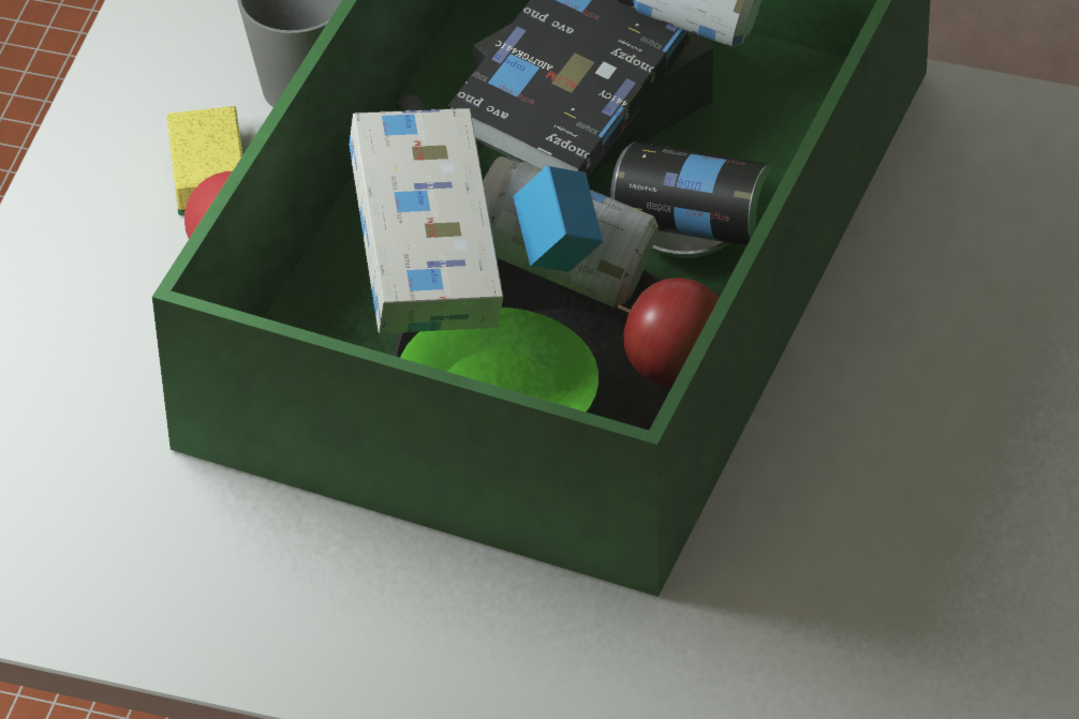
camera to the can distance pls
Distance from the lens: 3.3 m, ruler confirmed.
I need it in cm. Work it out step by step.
Depth ≈ 330.0 cm (as stated)
There's nothing to calculate: the depth is 330.0 cm.
